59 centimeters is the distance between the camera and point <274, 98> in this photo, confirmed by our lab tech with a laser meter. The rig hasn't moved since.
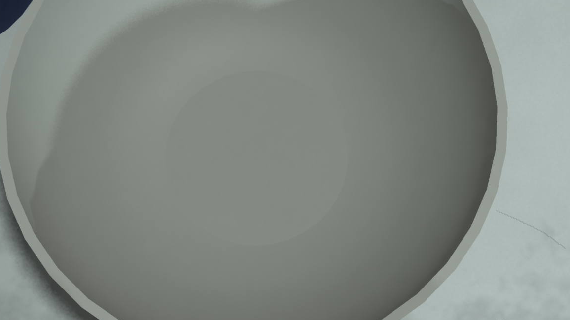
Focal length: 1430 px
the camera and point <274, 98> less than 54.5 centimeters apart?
no
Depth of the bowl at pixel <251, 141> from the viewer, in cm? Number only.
58.5
